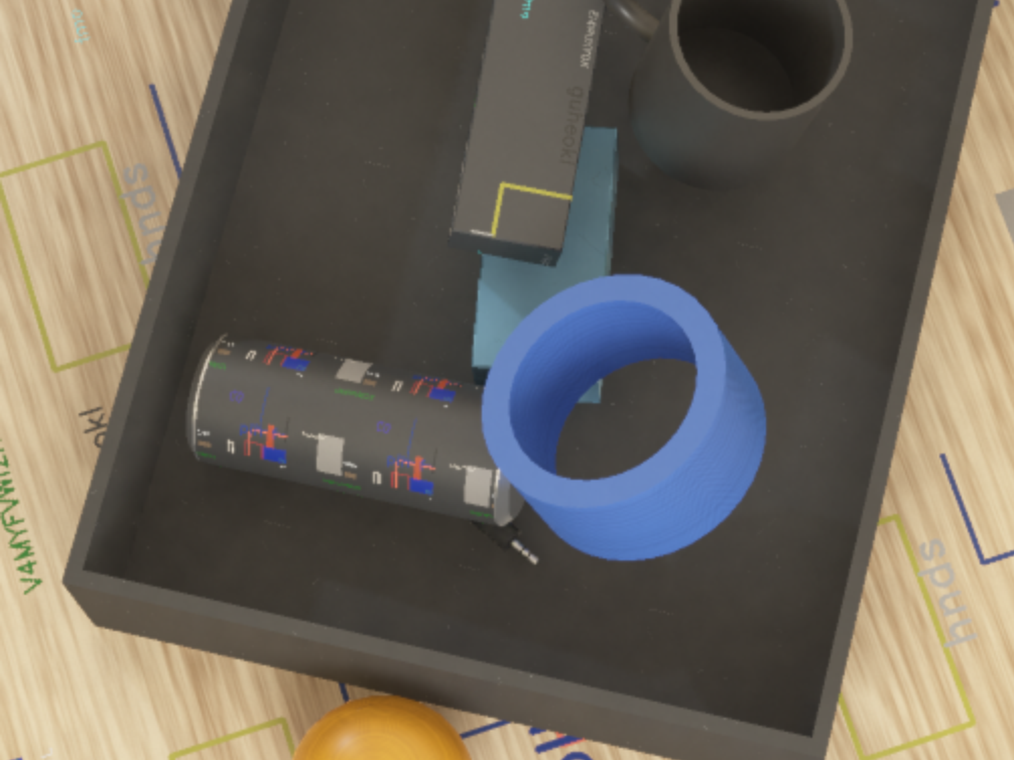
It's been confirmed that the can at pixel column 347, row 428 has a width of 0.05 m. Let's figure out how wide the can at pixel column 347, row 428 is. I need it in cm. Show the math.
Real span: about 5.0 cm (your figure)
No estimate is needed, so the answer is 5.0 cm.
